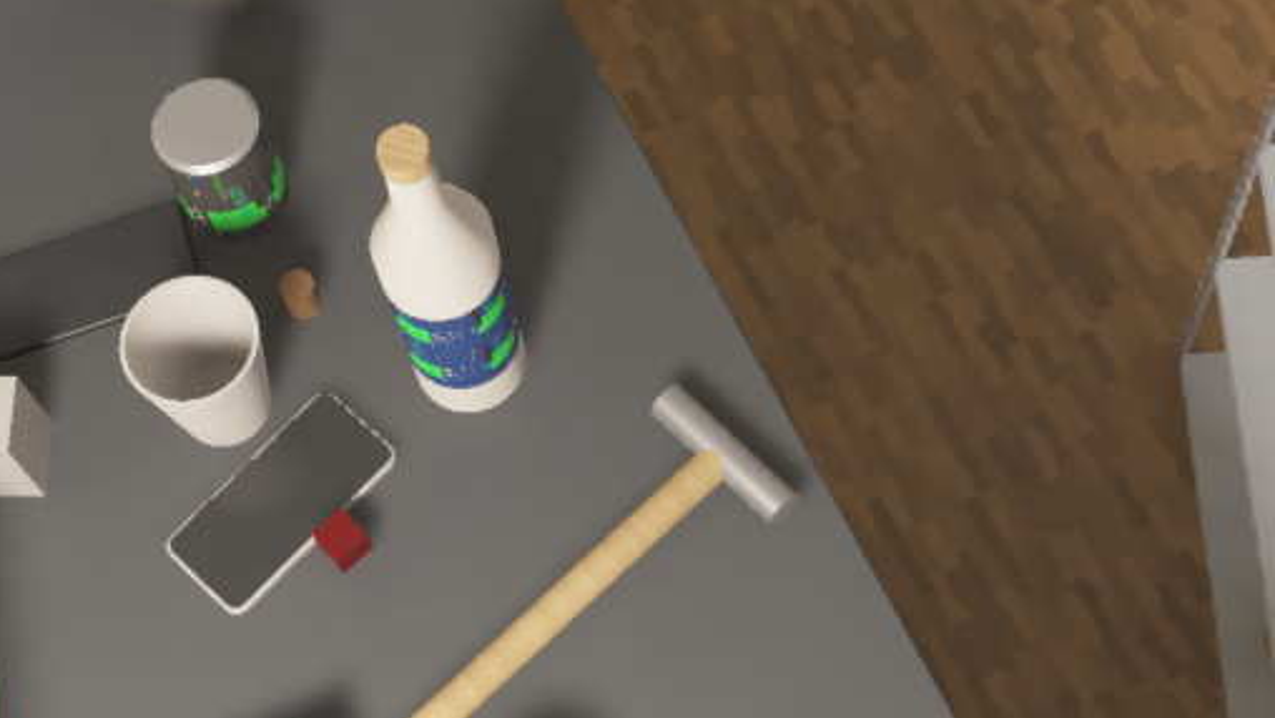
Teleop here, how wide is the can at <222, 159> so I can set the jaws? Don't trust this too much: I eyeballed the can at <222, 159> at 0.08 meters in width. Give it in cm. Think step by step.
Depth ≈ 155.8 cm
Edge pixels: (173, 184), (269, 136)
Size in pixels = sqrt((269 - 173)^2 + (184 - 136)^2) = 107 px
Focal length ≈ 2320 px
Physical size = depth * size in pixels / focal length = 155.8 * 107 / 2320 = 7.2 cm
